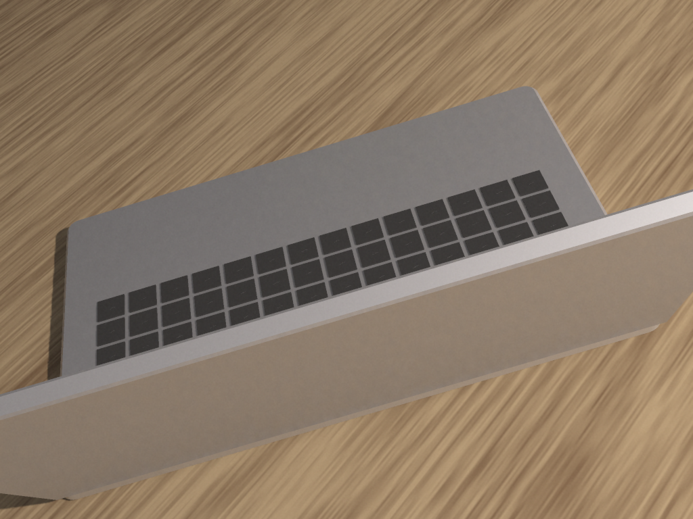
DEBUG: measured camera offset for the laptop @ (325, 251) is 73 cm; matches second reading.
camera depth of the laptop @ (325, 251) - 73 cm
